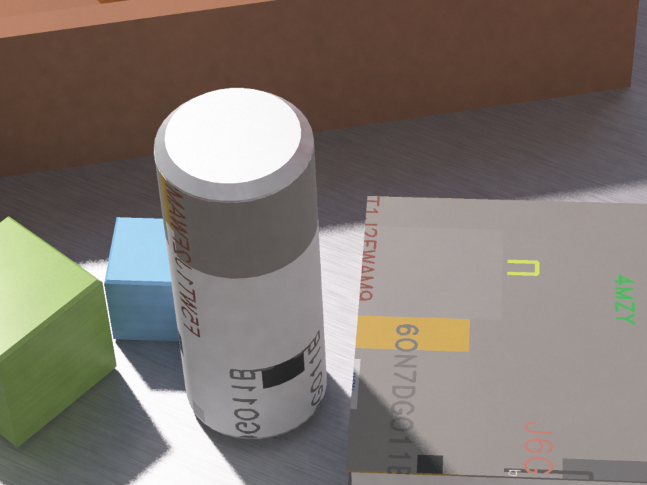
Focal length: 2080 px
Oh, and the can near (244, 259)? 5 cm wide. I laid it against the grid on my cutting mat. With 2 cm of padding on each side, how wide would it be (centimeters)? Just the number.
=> 9
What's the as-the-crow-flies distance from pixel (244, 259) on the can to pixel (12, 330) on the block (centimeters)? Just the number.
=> 10
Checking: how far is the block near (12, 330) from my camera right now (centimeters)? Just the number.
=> 72
